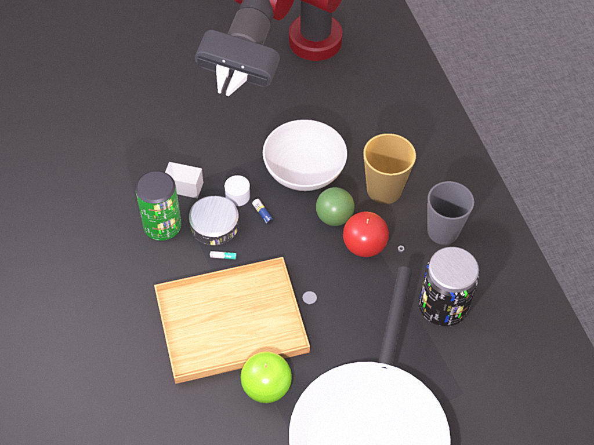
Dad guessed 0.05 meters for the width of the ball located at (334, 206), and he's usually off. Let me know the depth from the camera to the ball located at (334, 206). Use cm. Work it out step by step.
Real size ≈ 6.5 cm
Opposite edges: (316, 206), (354, 206)
Size in pixels = 354 − 316 = 38 px
Focal length ≈ 1000 px
Distance from the camera = focal length × real size ÷ size in pixels = 1000 × 6.5 ÷ 38 = 171.1 cm
